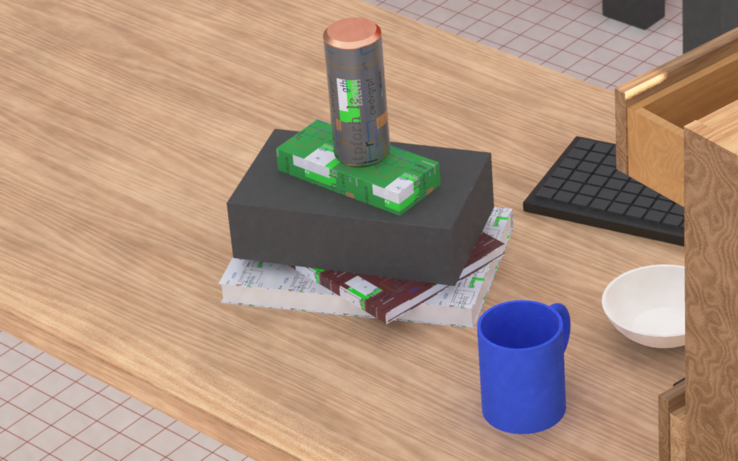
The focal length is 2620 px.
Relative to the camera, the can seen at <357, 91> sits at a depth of 7.8 feet.
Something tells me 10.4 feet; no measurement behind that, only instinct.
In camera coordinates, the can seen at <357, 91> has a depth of 7.8 feet.
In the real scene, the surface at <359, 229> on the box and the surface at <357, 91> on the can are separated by 0.4 feet, point to point.
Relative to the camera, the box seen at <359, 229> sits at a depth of 7.9 feet.
